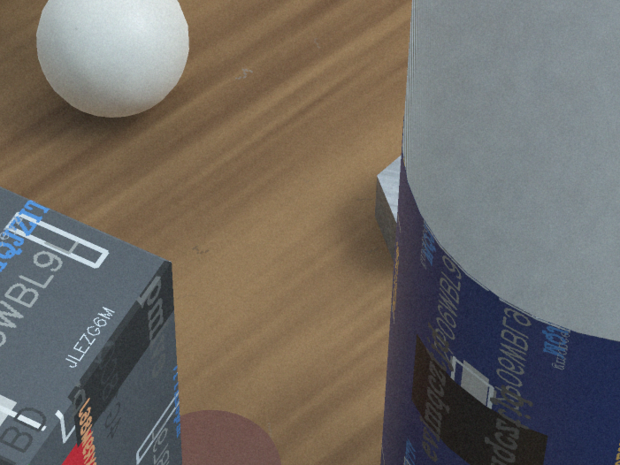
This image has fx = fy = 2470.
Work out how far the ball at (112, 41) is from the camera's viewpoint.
roughly 626 millimetres
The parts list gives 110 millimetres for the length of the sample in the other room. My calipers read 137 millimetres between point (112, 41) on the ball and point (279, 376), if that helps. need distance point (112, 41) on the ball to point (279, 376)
137 millimetres
